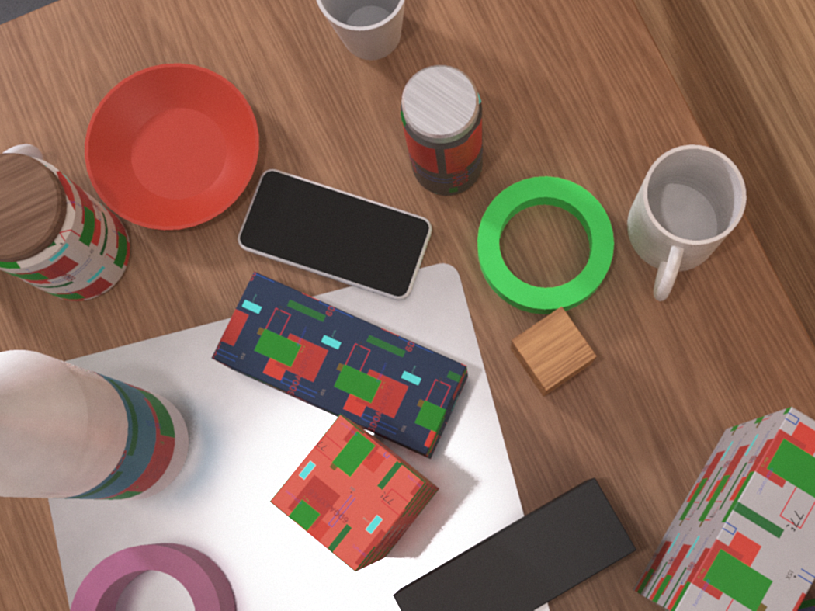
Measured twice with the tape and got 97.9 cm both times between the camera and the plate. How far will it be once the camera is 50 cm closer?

That comes to 47.9 cm.

